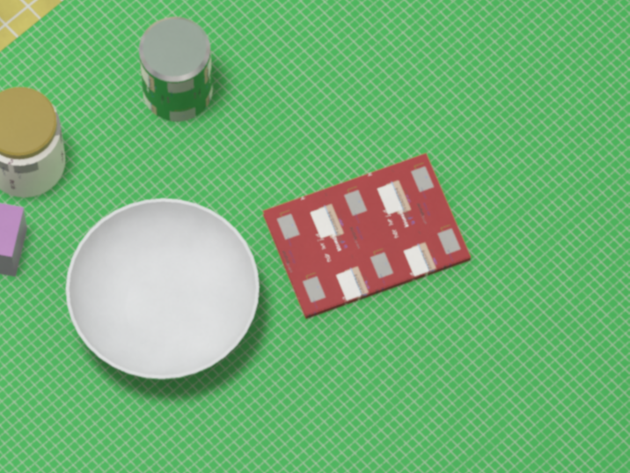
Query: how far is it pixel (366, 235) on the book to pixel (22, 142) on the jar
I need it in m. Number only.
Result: 0.4
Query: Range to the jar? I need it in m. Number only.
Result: 3.9
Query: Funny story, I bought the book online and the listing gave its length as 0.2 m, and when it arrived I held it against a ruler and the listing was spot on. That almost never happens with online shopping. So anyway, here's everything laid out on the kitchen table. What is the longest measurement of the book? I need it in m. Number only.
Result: 0.2
